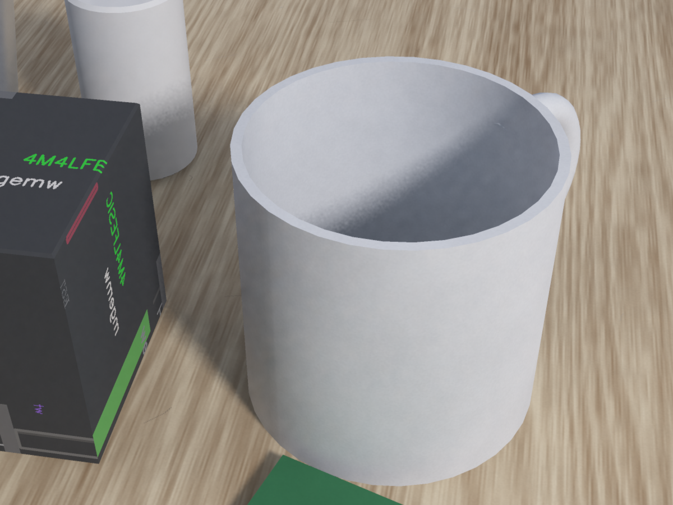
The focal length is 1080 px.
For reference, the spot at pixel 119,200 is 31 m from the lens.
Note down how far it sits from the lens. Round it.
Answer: It looks closer to 31 cm, so I'd double-check that 31 m.
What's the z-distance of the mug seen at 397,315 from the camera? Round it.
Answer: 27 cm
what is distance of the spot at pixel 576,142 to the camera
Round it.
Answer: 35 cm
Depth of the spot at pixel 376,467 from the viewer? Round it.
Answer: 31 cm
